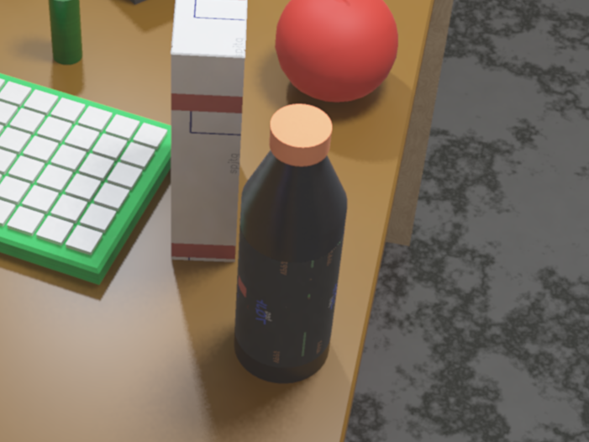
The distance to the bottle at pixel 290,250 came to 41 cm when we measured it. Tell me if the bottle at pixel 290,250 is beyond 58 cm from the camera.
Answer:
no
